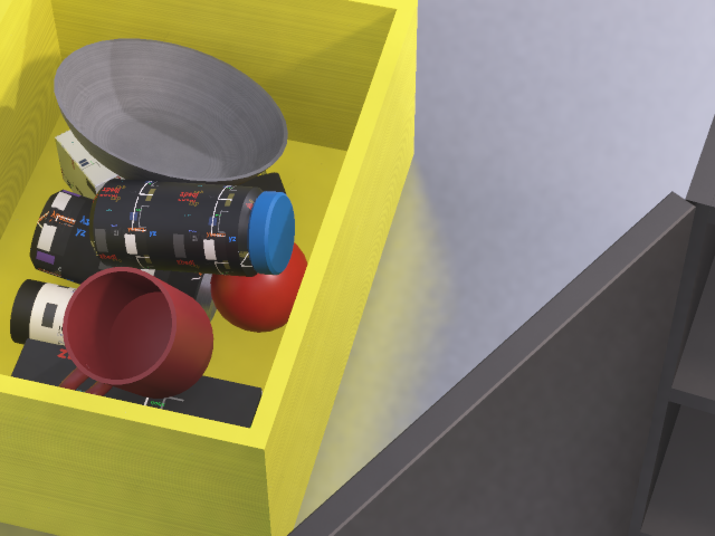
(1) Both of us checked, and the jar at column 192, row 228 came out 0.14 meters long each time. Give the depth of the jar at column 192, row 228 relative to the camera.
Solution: It's 1.29 meters away.
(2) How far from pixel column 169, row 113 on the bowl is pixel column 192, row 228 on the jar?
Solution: 0.19 meters
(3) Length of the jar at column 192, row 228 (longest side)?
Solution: 0.14 meters.
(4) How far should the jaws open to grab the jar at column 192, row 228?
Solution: 0.06 meters
